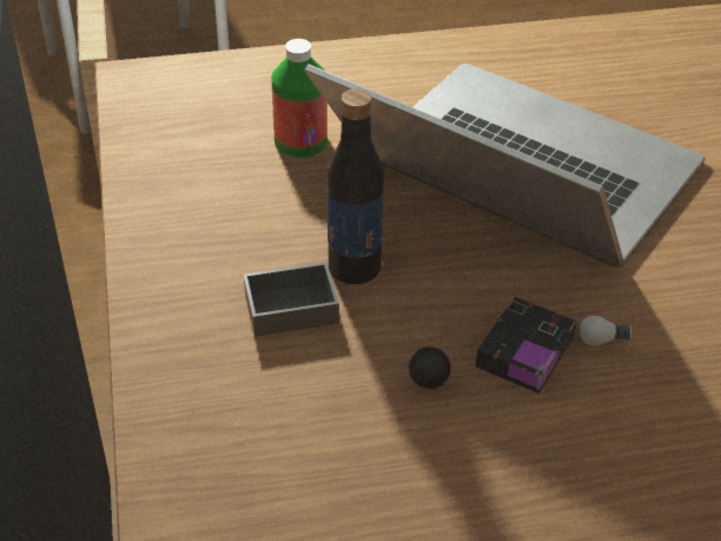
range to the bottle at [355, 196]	1.3 meters.
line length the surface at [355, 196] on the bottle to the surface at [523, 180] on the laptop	0.2 meters.
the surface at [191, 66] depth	1.6 meters.
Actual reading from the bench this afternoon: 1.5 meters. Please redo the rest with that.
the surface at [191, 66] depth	1.5 meters.
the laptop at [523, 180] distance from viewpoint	1.1 meters.
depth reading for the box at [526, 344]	1.1 meters.
